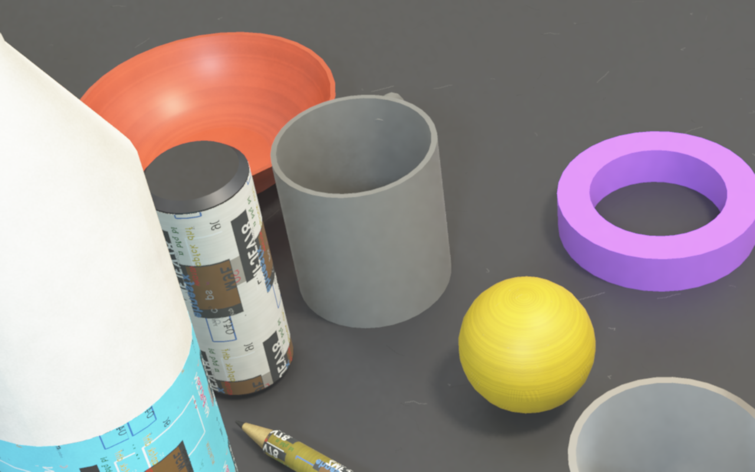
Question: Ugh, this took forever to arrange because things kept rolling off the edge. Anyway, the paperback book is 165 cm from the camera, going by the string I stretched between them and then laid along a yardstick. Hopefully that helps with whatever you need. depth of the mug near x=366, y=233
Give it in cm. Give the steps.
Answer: Actual size ≈ 12.7 cm
Endpoints: (347, 97), (376, 327)
Size in the image = √((376 − 347)² + (327 − 97)²) = 232 px
Focal length ≈ 1210 px
Depth = focal length × actual size ÷ size in the image = 1210 × 12.7 ÷ 232 = 66.2 cm
